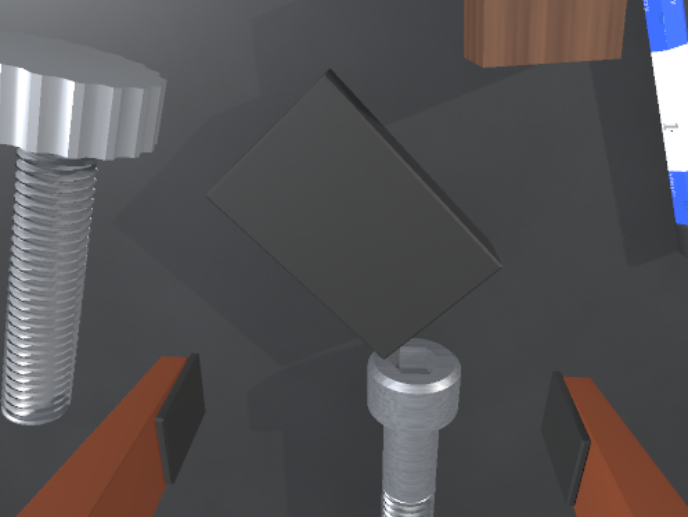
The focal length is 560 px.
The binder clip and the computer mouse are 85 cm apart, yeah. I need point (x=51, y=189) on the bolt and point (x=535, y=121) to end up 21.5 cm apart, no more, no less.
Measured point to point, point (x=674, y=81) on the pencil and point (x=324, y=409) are 15.9 cm apart.
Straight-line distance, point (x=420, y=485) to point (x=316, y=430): 4.6 cm.
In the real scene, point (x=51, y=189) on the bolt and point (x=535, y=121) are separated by 13.8 cm, point to point.
